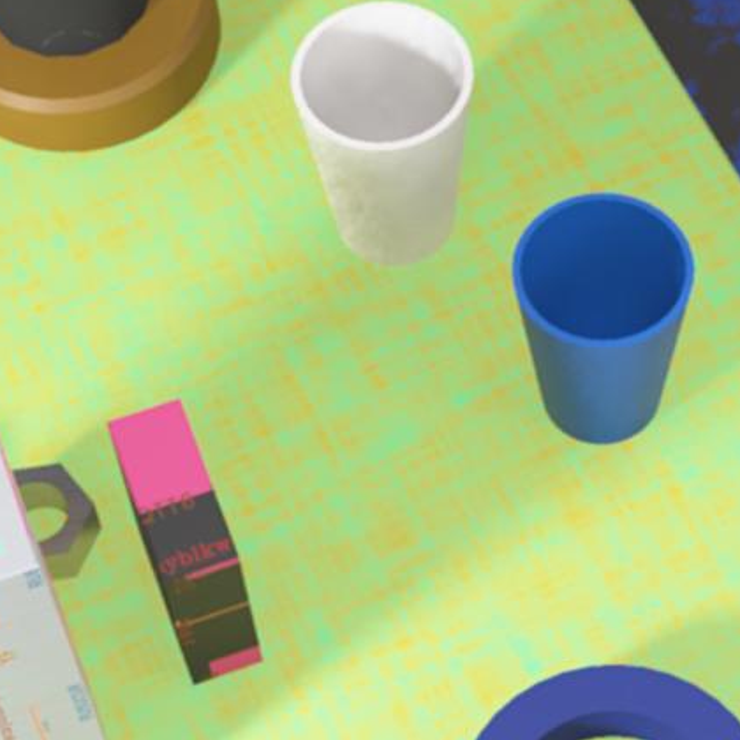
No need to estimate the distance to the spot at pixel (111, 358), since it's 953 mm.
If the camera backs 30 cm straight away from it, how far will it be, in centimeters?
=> 125.3 cm.
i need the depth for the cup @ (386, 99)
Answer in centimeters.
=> 95.3 cm.
